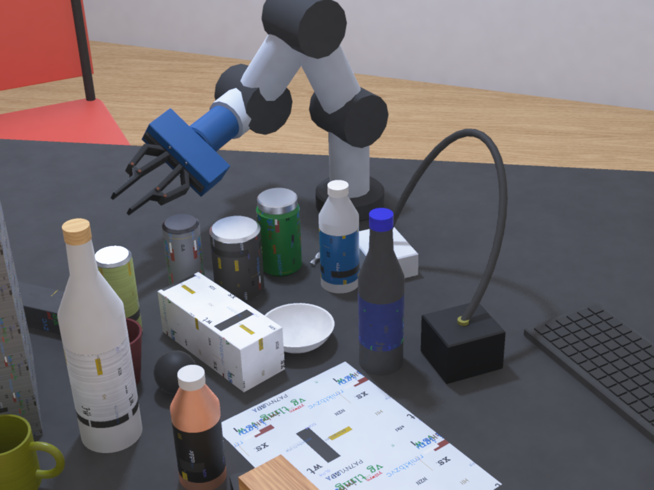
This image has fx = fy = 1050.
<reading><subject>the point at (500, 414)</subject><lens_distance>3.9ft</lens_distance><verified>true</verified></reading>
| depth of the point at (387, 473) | 3.7ft |
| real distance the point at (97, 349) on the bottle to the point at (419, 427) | 1.2ft |
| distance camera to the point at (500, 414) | 3.9ft |
